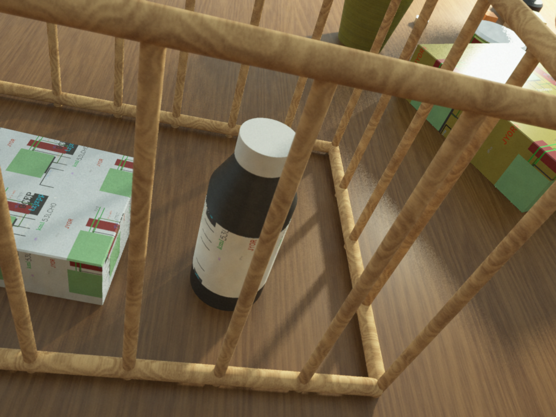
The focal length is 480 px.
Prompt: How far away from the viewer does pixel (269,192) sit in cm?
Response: 23.4

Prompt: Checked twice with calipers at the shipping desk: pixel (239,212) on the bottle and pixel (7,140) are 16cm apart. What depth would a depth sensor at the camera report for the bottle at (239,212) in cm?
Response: 23

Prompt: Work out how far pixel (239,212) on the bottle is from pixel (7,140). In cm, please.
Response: 16

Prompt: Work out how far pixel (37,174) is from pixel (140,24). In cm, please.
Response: 19.5

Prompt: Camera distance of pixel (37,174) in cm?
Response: 27.4

